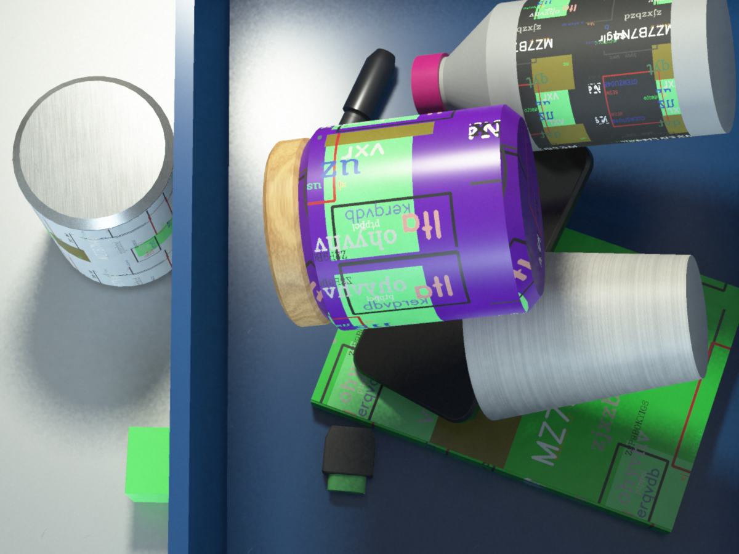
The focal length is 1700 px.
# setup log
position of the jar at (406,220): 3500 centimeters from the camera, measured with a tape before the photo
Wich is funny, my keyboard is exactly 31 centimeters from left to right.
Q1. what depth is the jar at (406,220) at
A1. 3500 centimeters can't be right. It looks like about 67 centimeters.

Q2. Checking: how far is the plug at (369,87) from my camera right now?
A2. 87 centimeters

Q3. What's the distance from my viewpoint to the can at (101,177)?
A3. 77 centimeters

